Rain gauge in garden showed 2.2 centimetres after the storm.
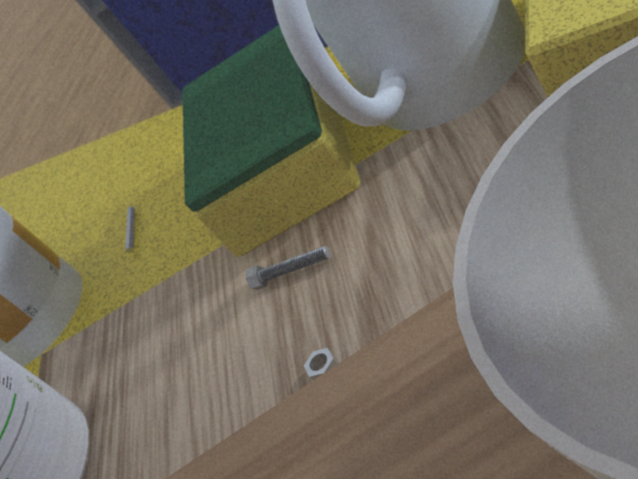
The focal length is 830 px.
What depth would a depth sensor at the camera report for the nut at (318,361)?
Close to 26.9 centimetres.
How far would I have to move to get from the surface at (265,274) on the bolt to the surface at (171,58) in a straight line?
That's roughly 61 centimetres.
